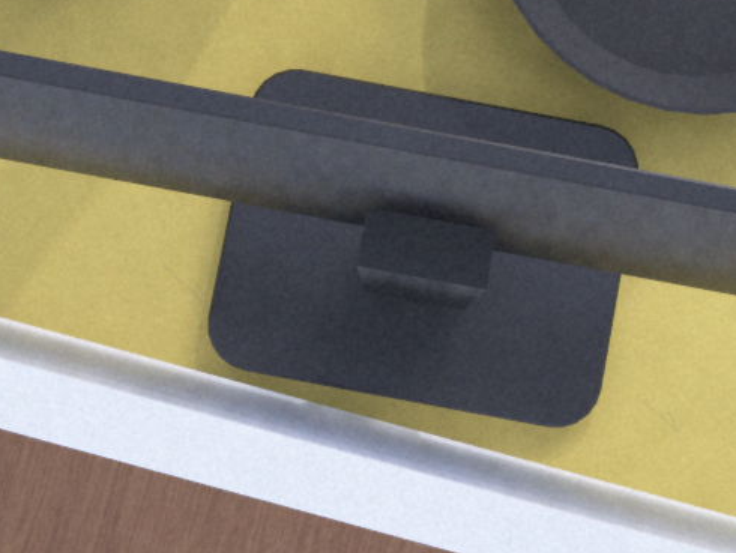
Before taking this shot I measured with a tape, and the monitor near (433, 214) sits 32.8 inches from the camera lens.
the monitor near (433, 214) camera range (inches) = 32.8
